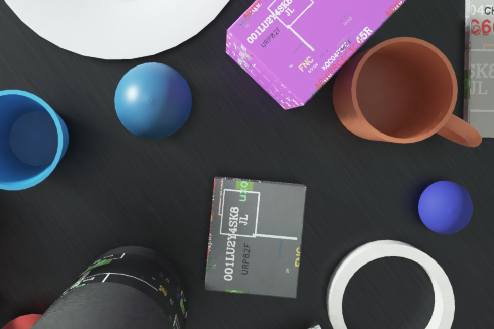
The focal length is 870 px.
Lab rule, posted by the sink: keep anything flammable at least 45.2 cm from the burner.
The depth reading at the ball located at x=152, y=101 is 61.5 cm.
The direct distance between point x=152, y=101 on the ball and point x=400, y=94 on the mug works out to 19.4 cm.
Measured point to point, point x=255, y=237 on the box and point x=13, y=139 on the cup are 20 cm apart.
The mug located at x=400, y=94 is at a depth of 66.7 cm.
